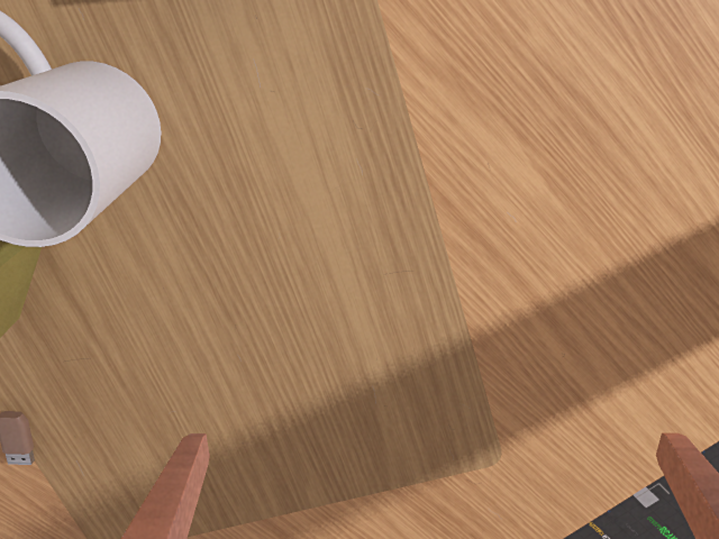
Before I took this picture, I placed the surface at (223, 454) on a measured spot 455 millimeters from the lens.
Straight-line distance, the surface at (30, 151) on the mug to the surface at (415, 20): 211 millimeters.
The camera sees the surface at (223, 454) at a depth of 455 millimeters.
